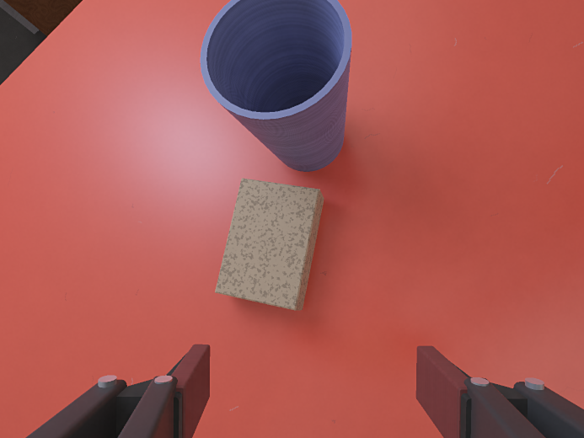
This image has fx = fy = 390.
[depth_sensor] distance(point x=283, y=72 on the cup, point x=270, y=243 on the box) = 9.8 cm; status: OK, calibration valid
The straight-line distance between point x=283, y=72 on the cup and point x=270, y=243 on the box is 9.8 cm.
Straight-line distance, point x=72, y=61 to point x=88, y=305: 19.3 cm.
